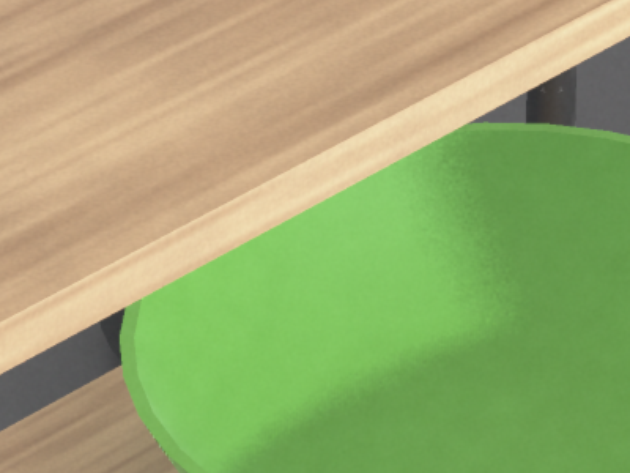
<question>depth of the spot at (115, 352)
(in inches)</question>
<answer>approximately 44.9 inches</answer>
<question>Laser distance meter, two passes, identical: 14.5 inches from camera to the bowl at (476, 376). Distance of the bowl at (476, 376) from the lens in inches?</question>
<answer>14.5 inches</answer>
